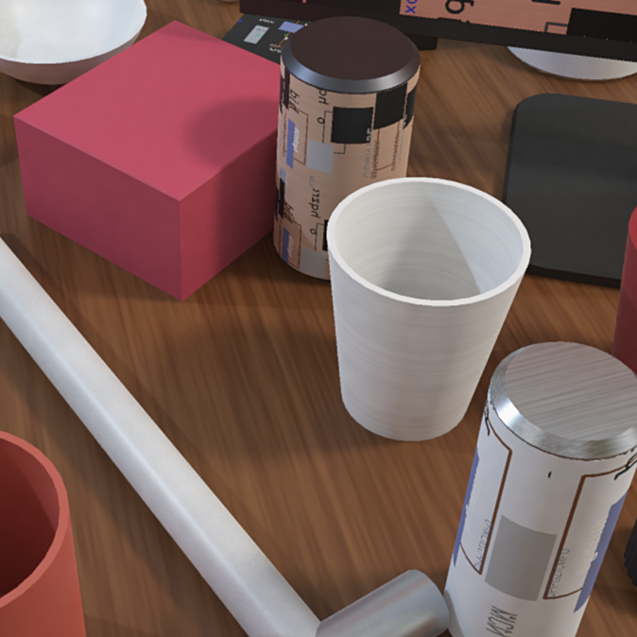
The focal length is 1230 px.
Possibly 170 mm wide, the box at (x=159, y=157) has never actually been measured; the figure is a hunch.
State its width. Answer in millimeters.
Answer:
About 130 millimeters
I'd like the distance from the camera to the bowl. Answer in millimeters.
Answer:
About 819 millimeters
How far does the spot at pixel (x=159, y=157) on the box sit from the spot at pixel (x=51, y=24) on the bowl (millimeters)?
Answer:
About 256 millimeters
